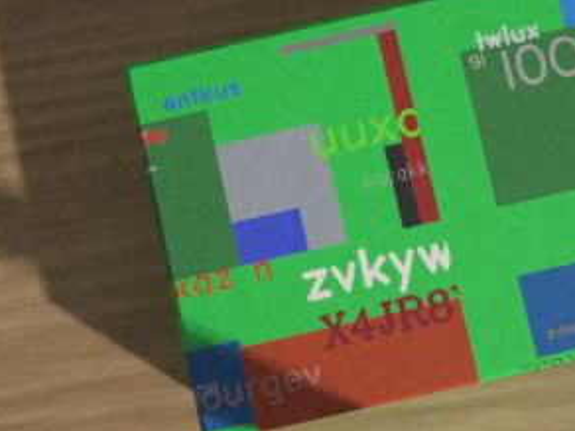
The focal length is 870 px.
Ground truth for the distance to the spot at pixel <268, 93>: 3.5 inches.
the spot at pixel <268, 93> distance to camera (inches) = 3.5
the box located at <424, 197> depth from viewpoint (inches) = 3.5
